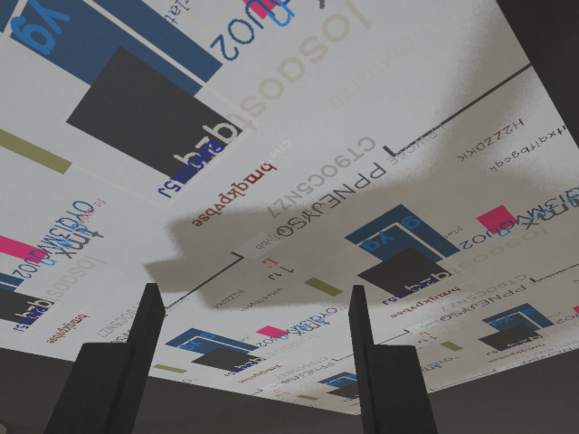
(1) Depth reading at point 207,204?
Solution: Roughly 113 mm from the viewpoint.
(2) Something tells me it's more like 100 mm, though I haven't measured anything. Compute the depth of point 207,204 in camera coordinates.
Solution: Roughly 113 mm from the viewpoint.
